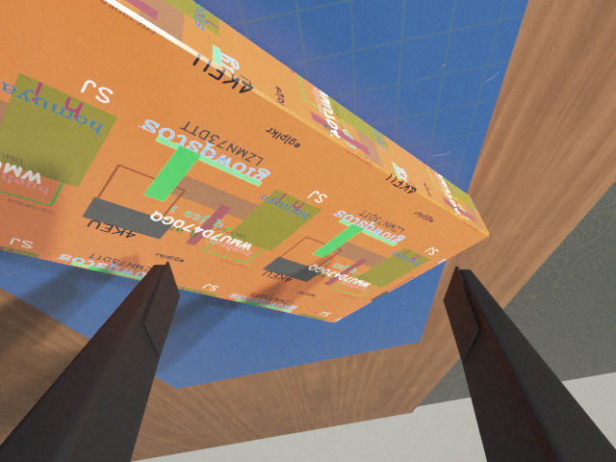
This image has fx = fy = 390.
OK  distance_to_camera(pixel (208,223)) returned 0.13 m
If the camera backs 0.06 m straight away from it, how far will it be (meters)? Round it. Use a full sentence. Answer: Going by the figure you gave, it's 0.19 m.
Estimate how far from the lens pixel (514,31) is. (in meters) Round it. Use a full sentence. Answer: Measured from the camera, pixel (514,31) is 0.12 m away.
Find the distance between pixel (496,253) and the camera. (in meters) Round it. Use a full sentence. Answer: Seen from the camera, pixel (496,253) lies at a depth of 0.23 m.
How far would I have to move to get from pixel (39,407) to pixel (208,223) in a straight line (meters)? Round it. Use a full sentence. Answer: A straight line from pixel (39,407) to pixel (208,223) would be 0.07 m long.
